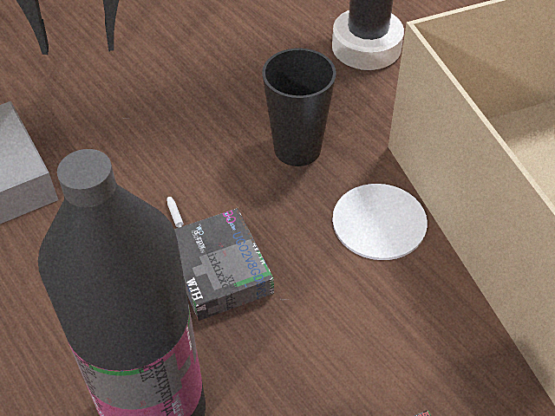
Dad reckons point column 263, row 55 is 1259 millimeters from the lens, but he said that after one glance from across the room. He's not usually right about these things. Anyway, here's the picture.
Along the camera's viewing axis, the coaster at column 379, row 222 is 809 millimeters out.
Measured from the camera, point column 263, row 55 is 976 millimeters away.
